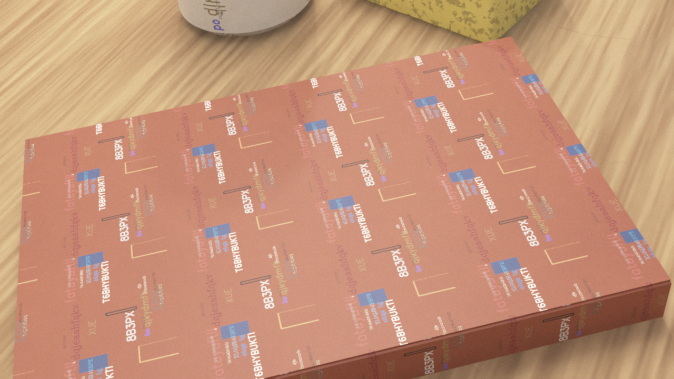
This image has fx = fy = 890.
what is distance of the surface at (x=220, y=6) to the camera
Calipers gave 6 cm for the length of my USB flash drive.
about 47.7 cm

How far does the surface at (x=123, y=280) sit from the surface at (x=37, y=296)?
about 3.4 cm

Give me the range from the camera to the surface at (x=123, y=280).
about 34.6 cm

